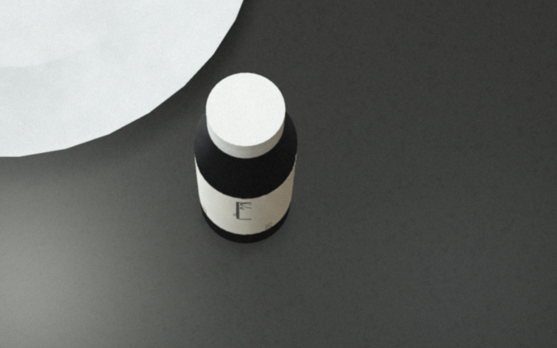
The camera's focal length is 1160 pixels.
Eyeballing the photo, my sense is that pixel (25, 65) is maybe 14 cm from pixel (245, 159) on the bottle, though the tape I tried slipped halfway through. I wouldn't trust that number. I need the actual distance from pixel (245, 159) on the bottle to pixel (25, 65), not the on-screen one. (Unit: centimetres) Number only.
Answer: 16.2
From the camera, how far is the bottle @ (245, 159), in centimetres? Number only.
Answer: 45
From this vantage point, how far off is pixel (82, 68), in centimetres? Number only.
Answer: 55.5
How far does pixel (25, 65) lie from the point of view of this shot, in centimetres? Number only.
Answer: 55.9
